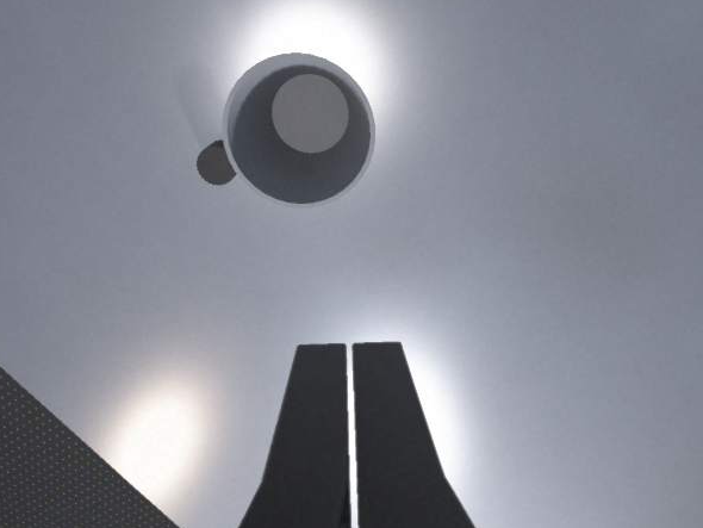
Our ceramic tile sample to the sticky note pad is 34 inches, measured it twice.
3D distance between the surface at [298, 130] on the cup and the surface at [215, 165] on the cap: 3 inches
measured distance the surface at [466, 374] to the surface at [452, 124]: 9 inches
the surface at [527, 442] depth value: 20 inches
